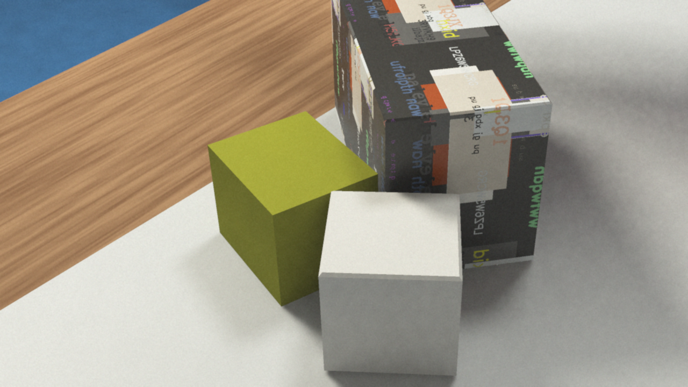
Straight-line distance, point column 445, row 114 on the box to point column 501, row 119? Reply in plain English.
The 3D distance between point column 445, row 114 on the box and point column 501, row 119 comes to 21 mm.
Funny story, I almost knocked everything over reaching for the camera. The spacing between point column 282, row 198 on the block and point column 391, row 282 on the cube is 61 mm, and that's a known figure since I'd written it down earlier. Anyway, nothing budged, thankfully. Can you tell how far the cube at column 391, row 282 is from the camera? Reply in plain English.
Along the camera's viewing axis, the cube at column 391, row 282 is 307 mm out.
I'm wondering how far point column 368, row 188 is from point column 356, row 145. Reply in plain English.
A straight line from point column 356, row 145 to point column 368, row 188 would be 60 mm long.
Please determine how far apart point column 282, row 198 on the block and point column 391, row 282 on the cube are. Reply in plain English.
The segment joining point column 282, row 198 on the block and point column 391, row 282 on the cube has a length of 61 mm.
